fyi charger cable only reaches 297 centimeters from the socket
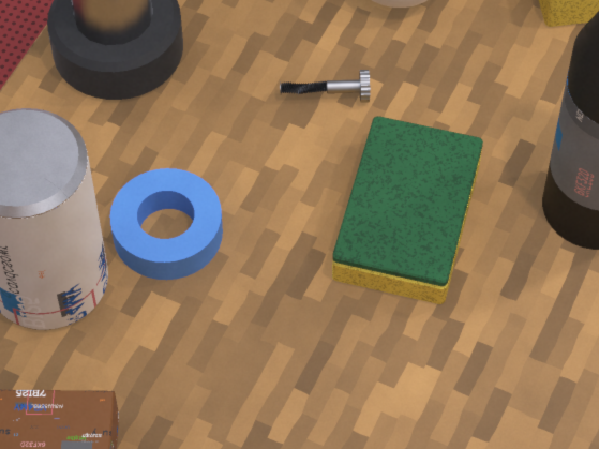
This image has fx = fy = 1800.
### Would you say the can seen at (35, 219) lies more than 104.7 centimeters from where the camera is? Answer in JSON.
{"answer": false}

